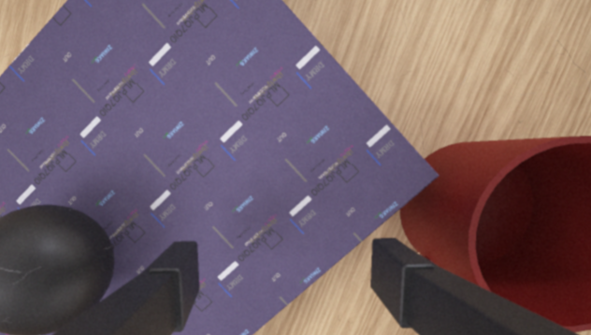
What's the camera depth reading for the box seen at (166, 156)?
It's about 158 millimeters away.
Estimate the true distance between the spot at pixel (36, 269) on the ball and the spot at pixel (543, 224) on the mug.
It's about 272 millimeters.
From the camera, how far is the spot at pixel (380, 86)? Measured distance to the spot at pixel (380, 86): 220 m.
That 220 m doesn't fit this picture. I'd estimate 220 millimeters.
